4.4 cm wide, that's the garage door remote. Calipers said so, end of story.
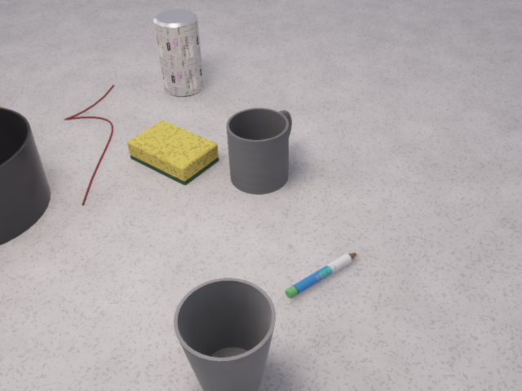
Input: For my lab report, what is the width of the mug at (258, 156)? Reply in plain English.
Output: Approximately 7.2 cm.
